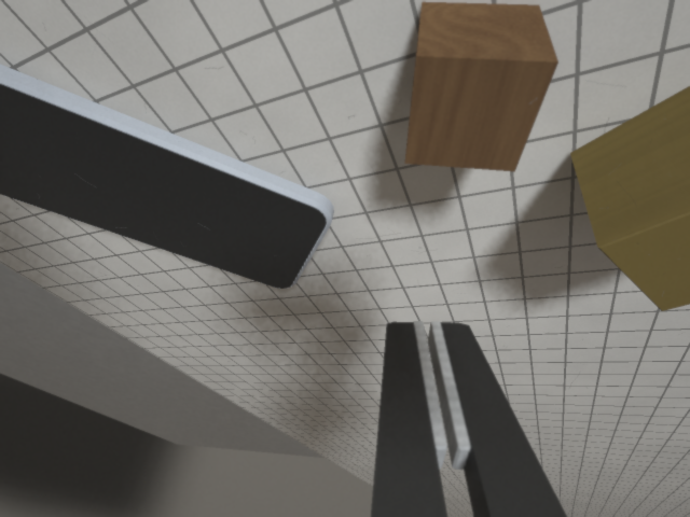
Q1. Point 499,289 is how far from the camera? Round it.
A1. 19 centimeters

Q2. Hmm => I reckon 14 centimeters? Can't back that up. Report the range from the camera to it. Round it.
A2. 19 centimeters

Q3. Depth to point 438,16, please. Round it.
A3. 9 centimeters

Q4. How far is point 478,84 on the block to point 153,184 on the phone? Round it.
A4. 13 centimeters

